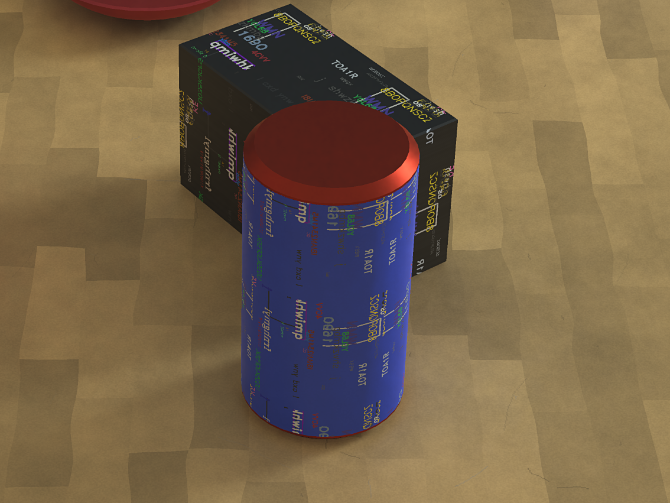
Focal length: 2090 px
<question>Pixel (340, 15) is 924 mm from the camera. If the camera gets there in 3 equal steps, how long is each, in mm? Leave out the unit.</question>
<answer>308</answer>
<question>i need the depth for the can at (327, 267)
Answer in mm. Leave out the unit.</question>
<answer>653</answer>
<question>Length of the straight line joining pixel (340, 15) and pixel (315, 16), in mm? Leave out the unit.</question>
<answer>11</answer>
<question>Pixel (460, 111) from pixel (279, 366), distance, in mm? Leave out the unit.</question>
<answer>217</answer>
